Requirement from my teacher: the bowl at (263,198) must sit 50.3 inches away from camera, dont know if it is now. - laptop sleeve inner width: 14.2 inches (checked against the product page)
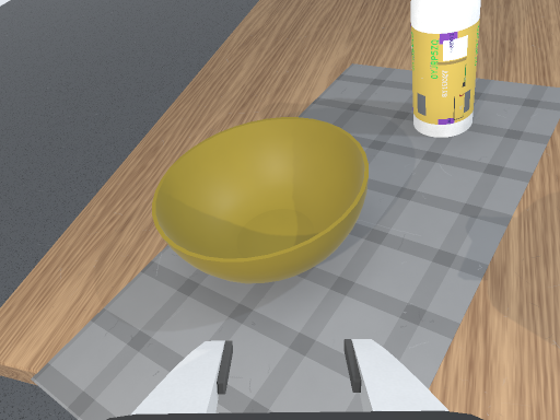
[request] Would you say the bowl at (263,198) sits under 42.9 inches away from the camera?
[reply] yep
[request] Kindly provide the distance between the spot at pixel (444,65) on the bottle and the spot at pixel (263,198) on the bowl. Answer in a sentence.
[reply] Measured point to point, the spot at pixel (444,65) on the bottle and the spot at pixel (263,198) on the bowl are 7.9 inches apart.
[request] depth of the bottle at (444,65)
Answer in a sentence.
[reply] The bottle at (444,65) sits 16.8 inches from the camera.
